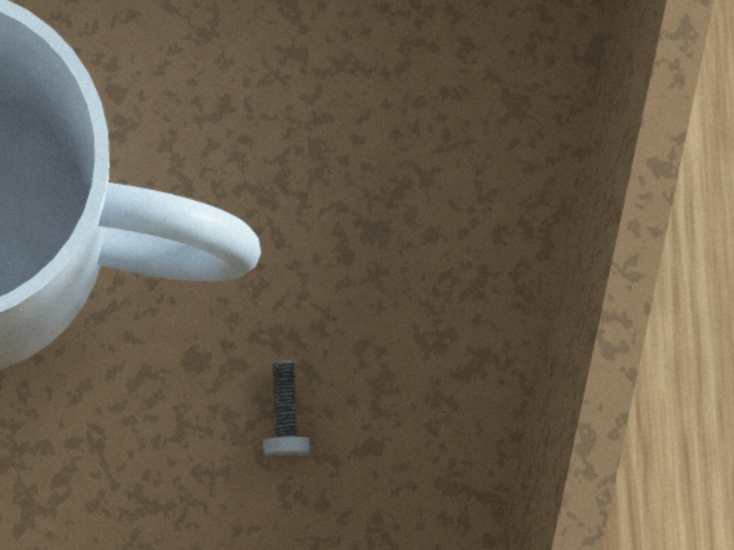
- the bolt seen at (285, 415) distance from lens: 56.3 cm.
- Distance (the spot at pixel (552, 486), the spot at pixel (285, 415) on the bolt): 7.8 cm.
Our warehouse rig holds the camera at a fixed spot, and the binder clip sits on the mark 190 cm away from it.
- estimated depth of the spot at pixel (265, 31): 58.6 cm.
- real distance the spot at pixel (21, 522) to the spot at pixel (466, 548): 11 cm.
